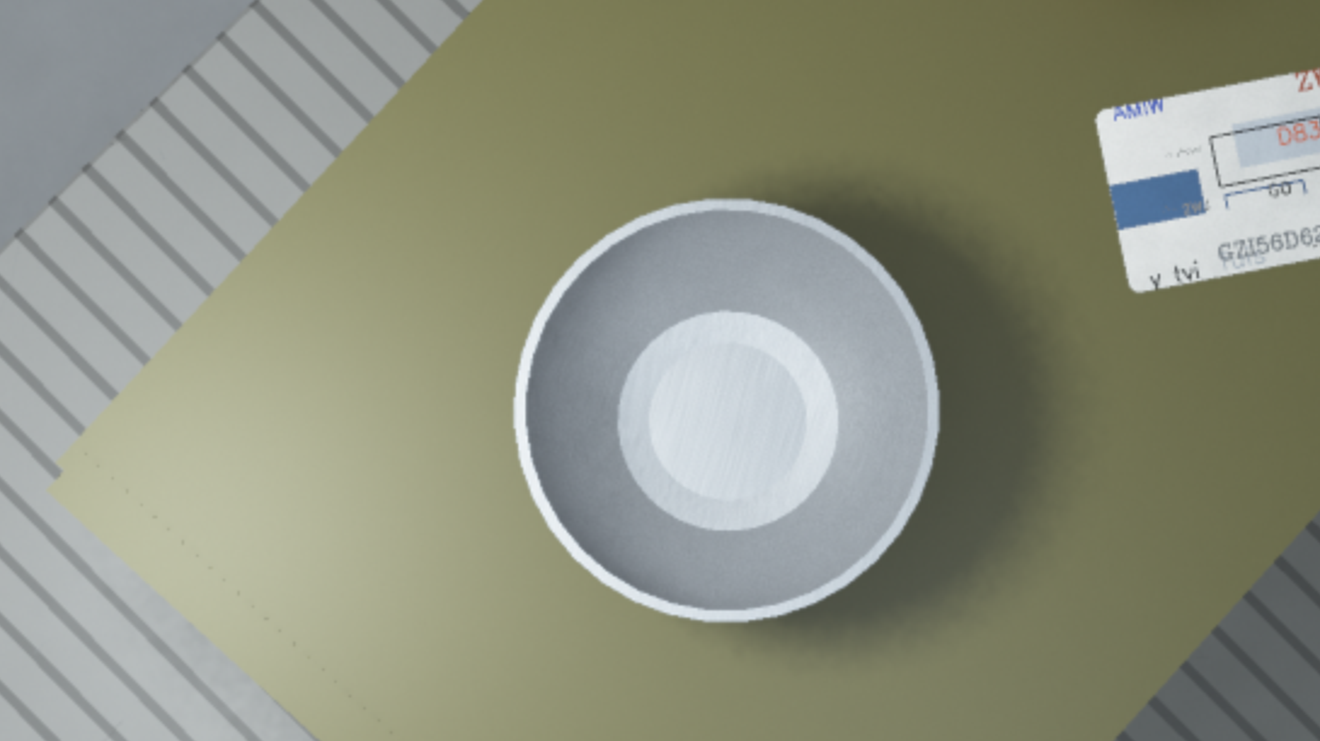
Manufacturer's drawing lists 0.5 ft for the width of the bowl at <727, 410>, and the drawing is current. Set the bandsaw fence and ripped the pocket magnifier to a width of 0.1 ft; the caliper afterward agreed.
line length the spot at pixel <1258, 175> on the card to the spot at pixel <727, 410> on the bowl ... 0.7 ft
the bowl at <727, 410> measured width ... 0.5 ft
